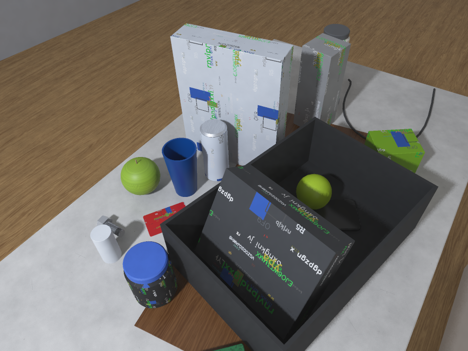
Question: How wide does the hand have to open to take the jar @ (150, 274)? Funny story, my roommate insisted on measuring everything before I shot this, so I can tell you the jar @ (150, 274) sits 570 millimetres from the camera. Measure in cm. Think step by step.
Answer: Distance ≈ 57.0 cm (as stated)
Opposite edges: (128, 284), (171, 264)
Apparent size = √((171 - 128)² + (284 - 264)²) = 47 px
Focal length ≈ 380 px
Actual size = distance × apparent size / focal length = 57.0 × 47 / 380 = 7.0 cm
